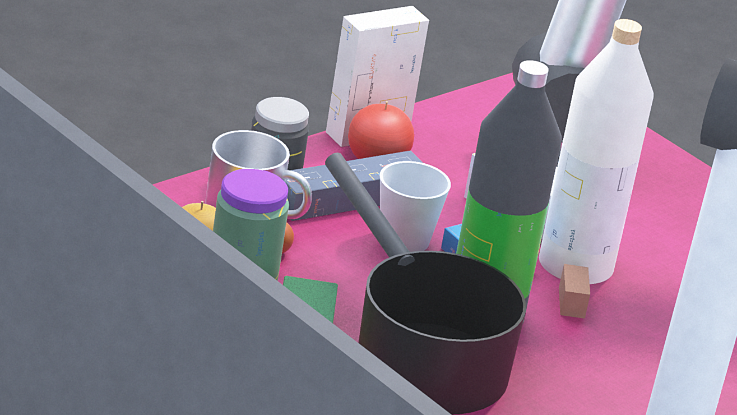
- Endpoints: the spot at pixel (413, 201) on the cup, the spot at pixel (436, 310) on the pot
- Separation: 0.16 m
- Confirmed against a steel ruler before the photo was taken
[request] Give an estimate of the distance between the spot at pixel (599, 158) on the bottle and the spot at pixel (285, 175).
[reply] I get 0.38 m.
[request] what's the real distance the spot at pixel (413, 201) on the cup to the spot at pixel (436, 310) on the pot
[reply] 0.16 m
